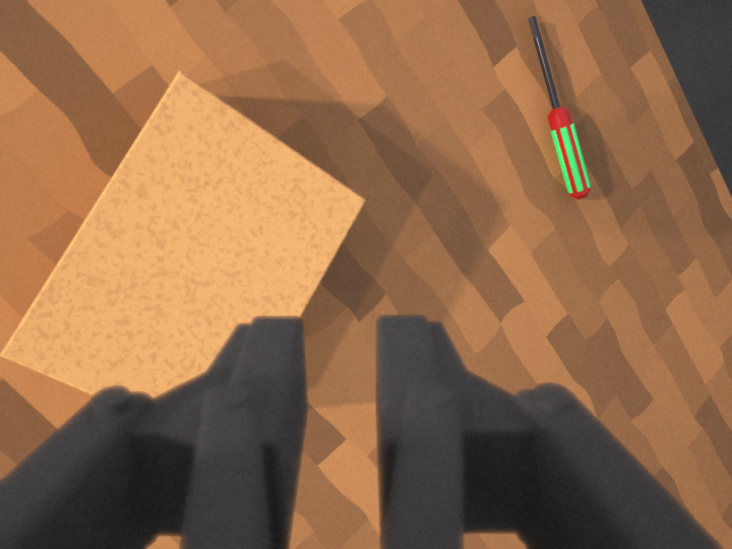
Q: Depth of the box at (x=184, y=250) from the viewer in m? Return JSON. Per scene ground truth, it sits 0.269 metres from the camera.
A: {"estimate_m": 0.269}
